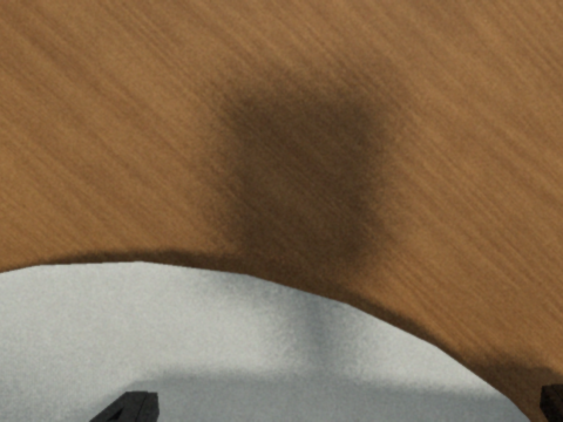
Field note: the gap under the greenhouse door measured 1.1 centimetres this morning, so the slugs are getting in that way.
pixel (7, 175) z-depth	13.4 centimetres
